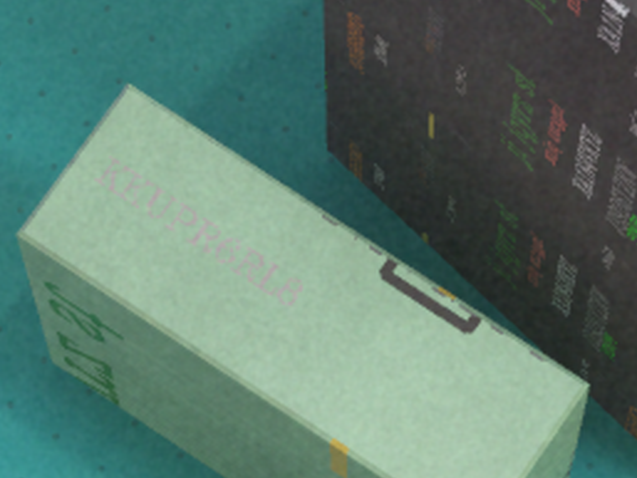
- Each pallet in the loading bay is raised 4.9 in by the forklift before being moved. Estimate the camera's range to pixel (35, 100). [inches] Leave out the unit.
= 26.8
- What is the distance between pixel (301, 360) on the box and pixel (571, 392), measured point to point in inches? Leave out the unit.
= 1.6
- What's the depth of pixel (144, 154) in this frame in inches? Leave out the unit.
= 23.6
